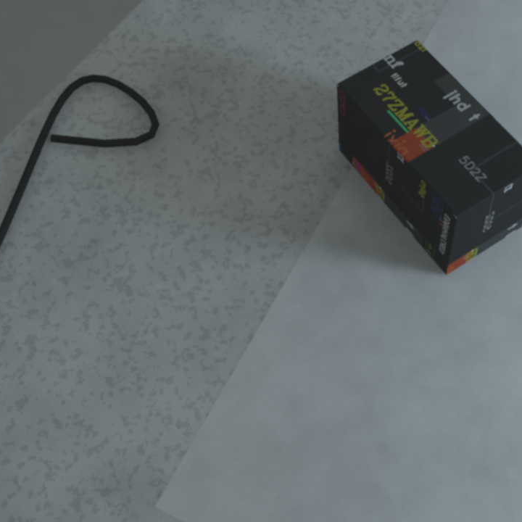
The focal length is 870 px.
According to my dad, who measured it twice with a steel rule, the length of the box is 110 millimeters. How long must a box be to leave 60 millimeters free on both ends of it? 230 millimeters
